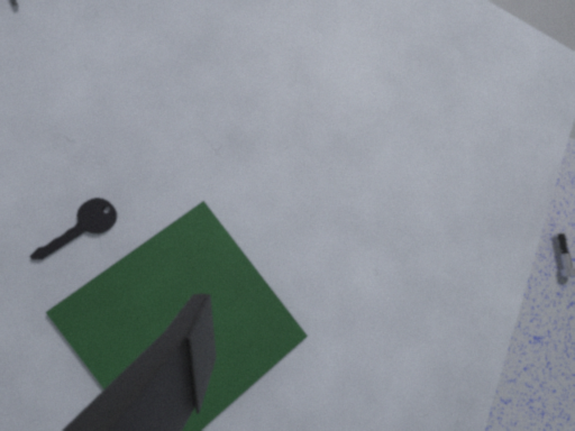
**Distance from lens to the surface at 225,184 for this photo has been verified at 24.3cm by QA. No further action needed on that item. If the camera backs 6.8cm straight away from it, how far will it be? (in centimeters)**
31.1cm

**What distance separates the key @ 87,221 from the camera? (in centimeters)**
about 22.1cm

